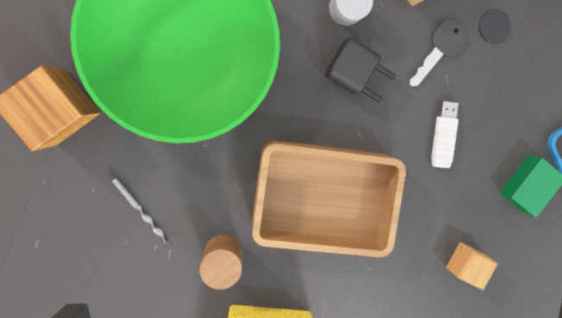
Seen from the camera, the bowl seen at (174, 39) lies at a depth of 31.1 cm.
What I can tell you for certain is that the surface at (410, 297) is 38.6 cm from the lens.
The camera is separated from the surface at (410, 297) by 38.6 cm.
